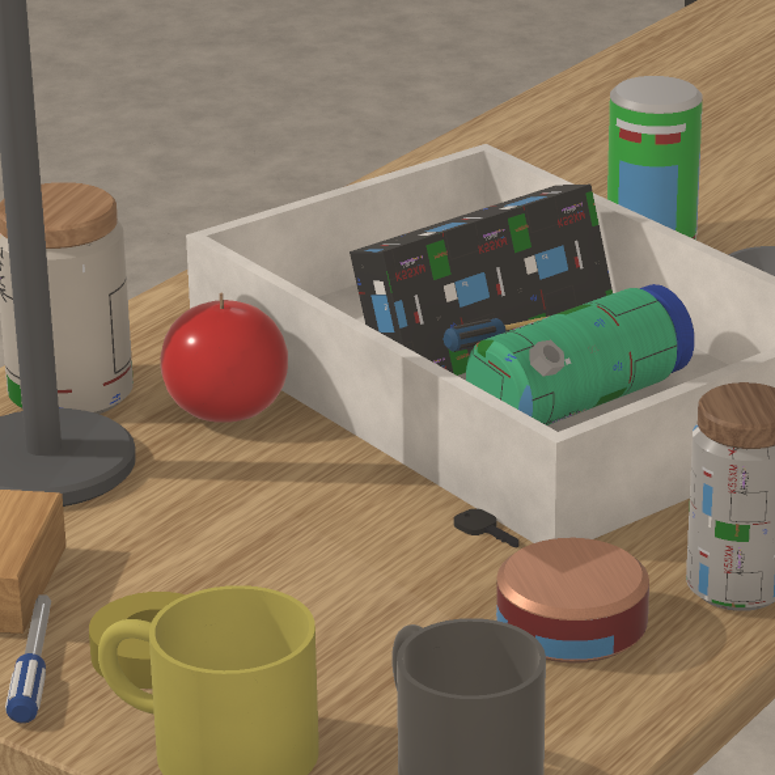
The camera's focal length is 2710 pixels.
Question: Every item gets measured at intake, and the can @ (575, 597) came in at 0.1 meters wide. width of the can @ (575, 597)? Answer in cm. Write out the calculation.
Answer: Actual size ≈ 10.0 cm (as stated)
So the width is 10.0 cm.
